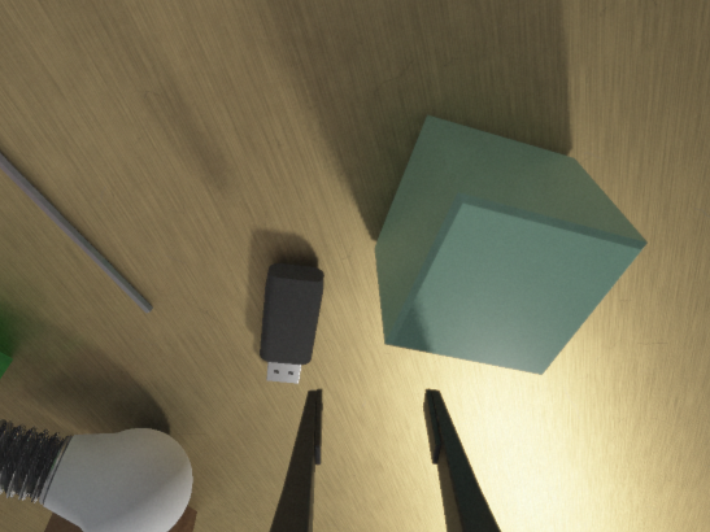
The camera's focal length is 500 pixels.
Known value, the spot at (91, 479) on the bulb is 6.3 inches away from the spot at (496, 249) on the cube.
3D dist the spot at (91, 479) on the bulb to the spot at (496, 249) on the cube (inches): 6.3
